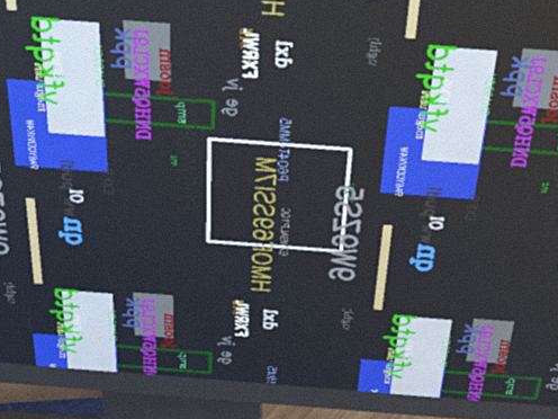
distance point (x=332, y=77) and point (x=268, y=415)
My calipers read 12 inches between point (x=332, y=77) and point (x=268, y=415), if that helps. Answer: 12 inches
